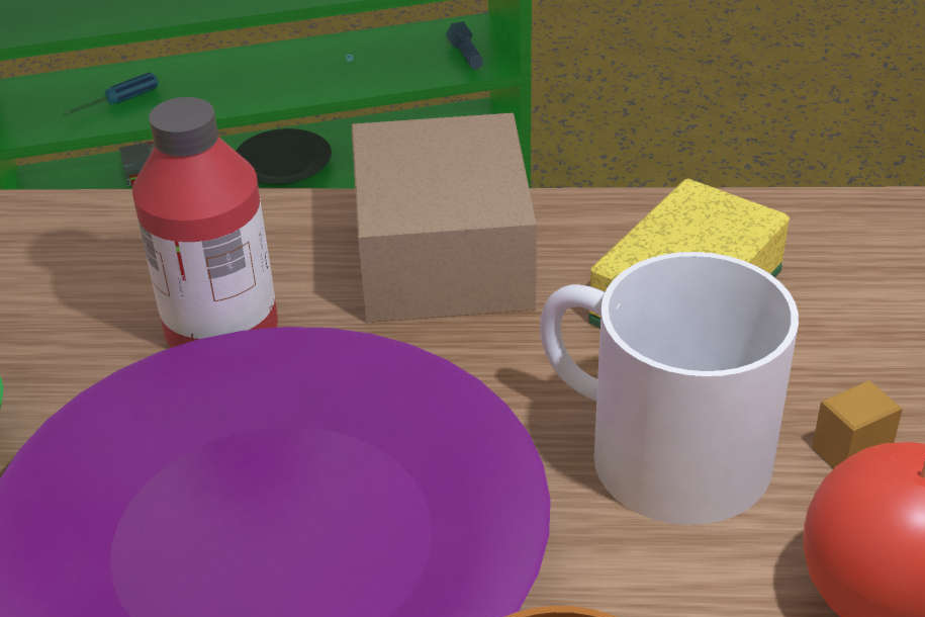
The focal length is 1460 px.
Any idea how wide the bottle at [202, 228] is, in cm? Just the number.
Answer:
5.8
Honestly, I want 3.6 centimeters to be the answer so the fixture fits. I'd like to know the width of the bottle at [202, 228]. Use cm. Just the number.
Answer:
5.8
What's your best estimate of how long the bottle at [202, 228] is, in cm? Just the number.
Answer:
11.6
